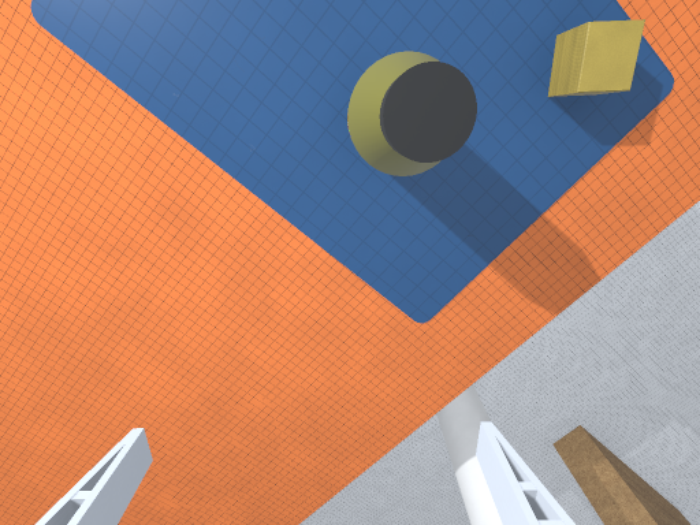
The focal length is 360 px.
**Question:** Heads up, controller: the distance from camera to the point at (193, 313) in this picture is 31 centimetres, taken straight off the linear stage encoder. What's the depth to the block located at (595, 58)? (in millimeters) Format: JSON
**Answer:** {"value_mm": 212}

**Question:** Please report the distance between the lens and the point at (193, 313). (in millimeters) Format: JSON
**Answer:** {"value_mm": 310}

